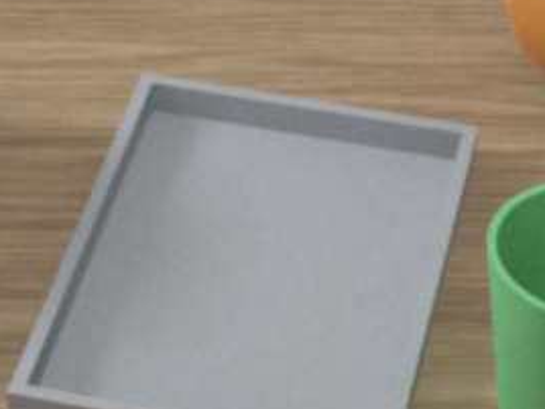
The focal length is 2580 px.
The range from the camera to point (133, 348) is 994 mm.
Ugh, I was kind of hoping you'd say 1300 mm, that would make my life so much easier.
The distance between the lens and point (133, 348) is 994 mm.
